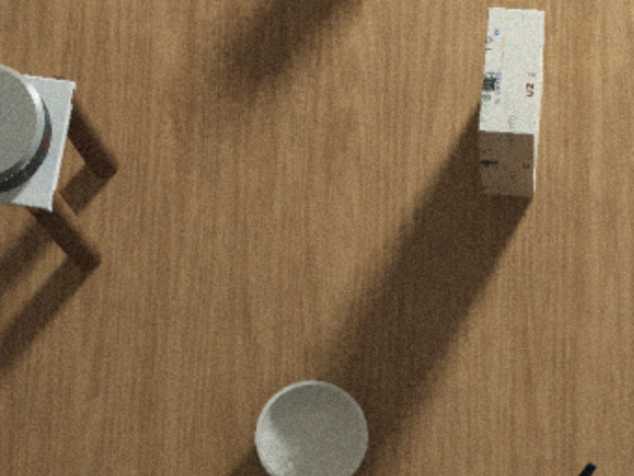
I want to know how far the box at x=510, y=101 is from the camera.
1.61 meters.
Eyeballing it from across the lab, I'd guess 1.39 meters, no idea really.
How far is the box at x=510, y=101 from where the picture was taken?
1.61 meters.
